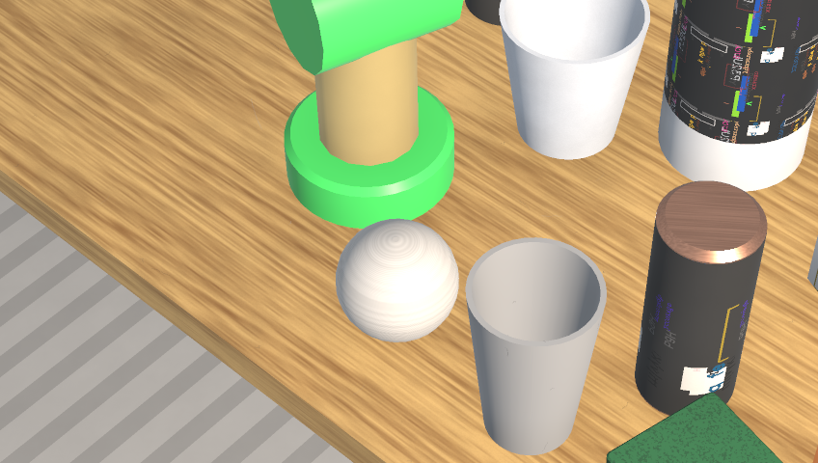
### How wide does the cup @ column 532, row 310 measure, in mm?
61 millimeters

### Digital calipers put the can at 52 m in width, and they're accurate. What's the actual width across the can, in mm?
It looks closer to 52 millimeters, so I'd double-check that 52 m.

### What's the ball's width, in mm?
65 millimeters

